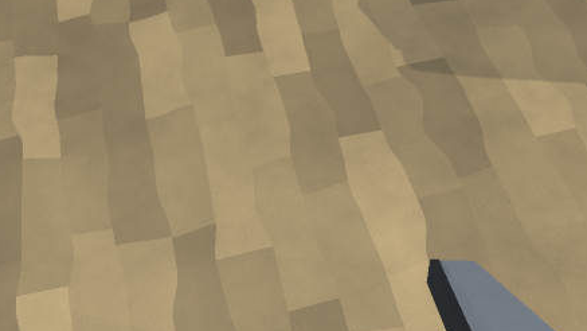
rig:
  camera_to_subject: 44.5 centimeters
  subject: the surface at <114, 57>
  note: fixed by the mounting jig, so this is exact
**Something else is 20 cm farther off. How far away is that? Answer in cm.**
64.5 cm

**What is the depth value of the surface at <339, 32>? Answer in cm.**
44.9 cm

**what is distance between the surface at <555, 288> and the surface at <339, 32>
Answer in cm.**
20.9 cm

